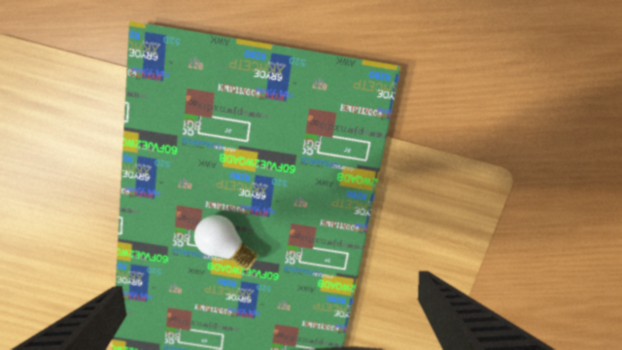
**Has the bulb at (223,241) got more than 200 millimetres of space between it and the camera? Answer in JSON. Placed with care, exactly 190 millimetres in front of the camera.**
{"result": false}

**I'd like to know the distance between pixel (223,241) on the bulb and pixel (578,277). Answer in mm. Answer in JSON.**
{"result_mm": 191}

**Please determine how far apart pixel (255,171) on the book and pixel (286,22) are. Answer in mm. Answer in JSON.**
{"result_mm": 73}

